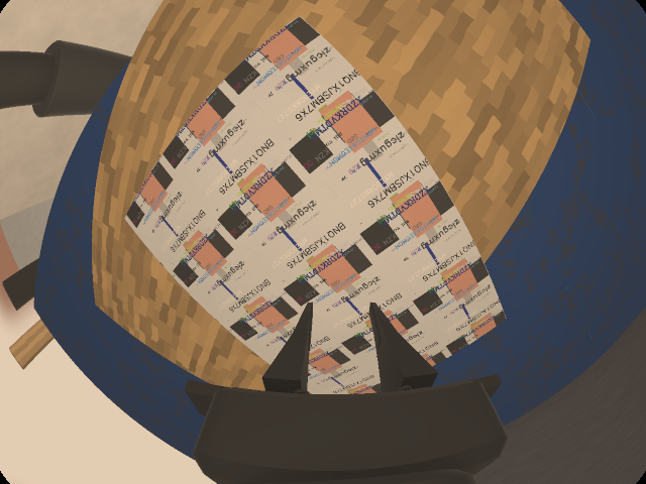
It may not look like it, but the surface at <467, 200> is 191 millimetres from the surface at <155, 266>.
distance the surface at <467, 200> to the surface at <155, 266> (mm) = 191
